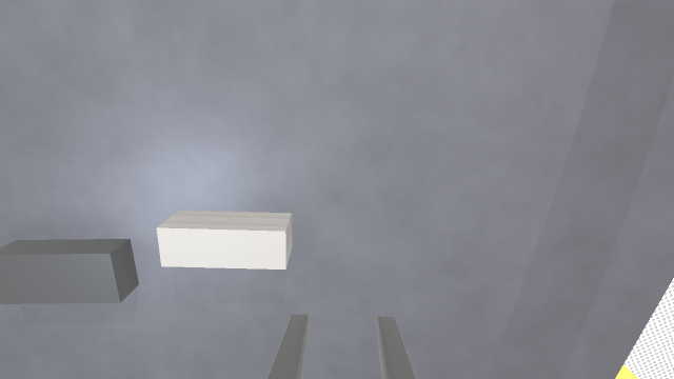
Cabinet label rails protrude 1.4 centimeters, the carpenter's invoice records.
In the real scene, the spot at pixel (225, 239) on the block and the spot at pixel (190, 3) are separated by 20 centimeters, point to point.
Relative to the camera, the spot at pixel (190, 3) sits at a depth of 28 centimeters.
